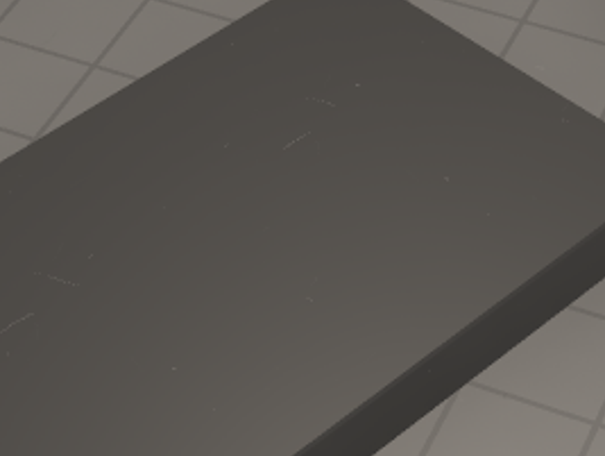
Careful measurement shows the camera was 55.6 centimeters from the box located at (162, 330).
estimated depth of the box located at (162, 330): 55.6 centimeters
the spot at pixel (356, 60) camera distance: 63.2 centimeters
